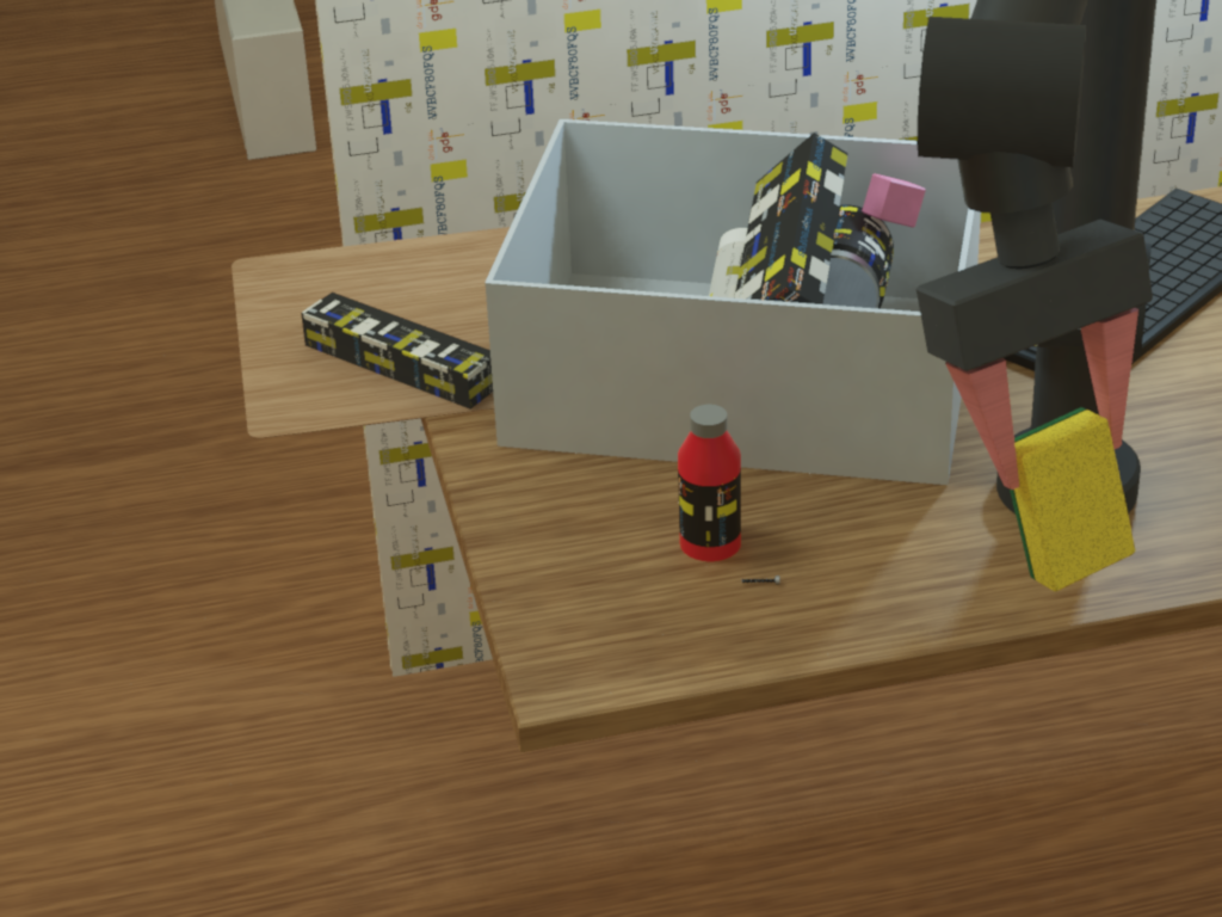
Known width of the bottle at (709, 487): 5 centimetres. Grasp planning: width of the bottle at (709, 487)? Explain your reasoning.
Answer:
True span = 5.0 cm (as stated)
So the width is 5.0 cm.
